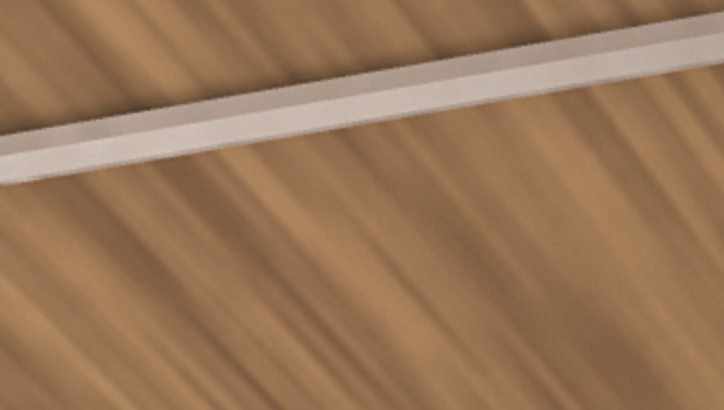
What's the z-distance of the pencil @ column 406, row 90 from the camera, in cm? 21.2 cm
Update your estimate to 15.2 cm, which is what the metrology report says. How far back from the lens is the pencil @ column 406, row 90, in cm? 15.2 cm
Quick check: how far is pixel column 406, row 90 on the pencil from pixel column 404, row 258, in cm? 2.2 cm
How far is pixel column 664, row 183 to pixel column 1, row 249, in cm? 7.1 cm
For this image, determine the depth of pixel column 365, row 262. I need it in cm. 16.6 cm
